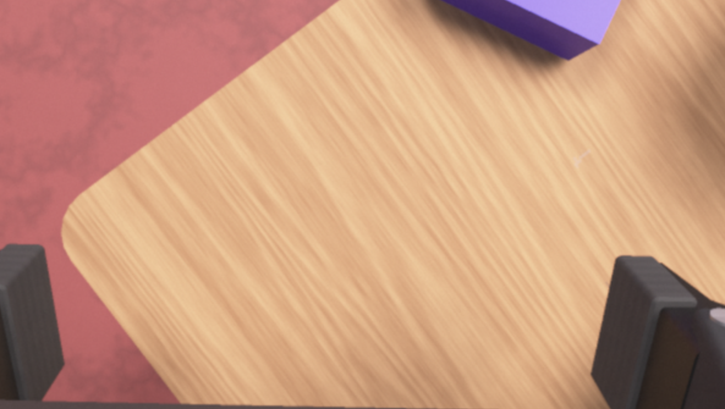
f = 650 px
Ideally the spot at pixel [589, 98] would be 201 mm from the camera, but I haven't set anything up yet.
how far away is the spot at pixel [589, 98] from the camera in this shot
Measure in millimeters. 170 mm.
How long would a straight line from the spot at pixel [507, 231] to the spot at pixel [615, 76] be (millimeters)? 48 mm.
